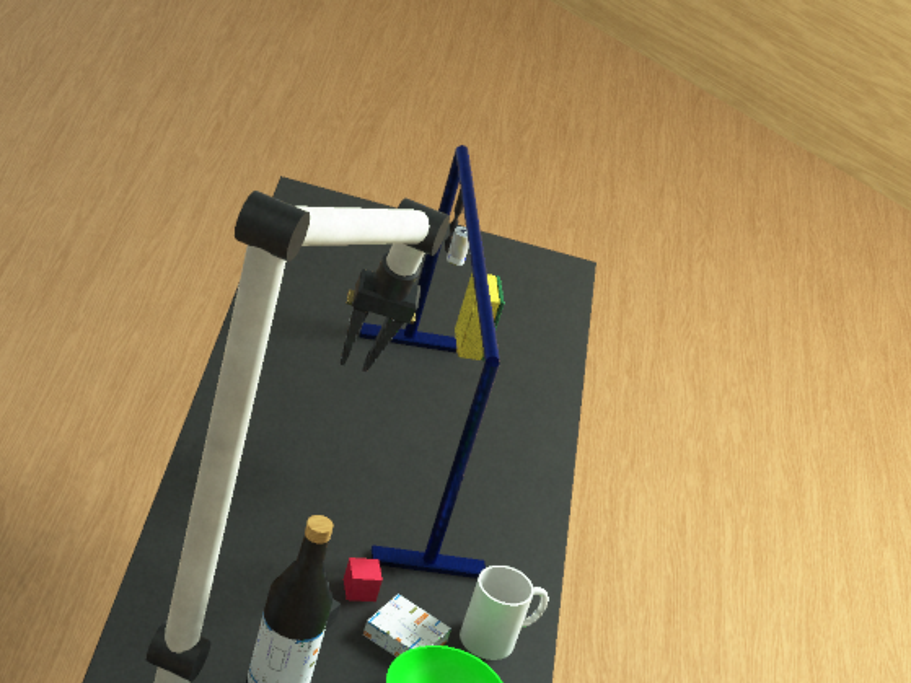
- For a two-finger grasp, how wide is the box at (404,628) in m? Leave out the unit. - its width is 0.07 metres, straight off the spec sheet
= 0.07
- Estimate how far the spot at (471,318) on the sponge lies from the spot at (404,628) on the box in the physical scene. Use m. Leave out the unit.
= 0.38
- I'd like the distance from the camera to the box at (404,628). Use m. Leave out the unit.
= 2.17
